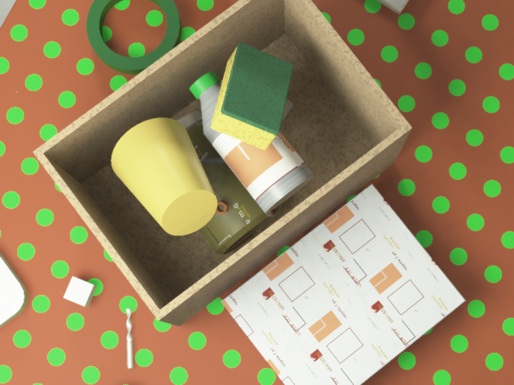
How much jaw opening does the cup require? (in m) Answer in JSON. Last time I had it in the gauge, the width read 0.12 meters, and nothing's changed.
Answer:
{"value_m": 0.12}
